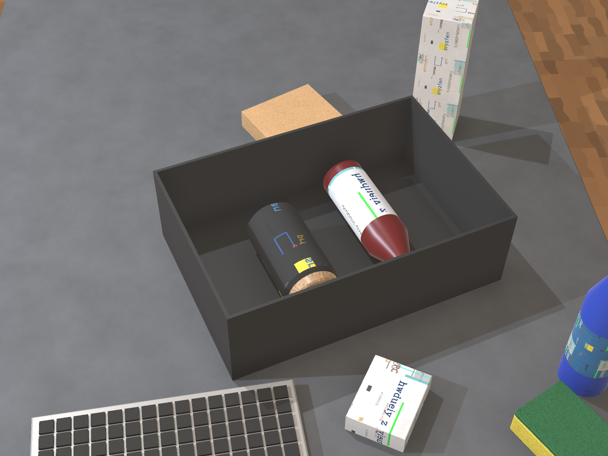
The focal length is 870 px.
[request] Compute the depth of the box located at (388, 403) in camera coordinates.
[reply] Looks like 989 mm.
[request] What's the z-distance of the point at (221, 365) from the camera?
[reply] Around 1057 mm.
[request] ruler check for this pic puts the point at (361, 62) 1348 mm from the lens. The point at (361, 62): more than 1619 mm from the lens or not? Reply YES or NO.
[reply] NO
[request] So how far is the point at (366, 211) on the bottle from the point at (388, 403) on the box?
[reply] 251 mm
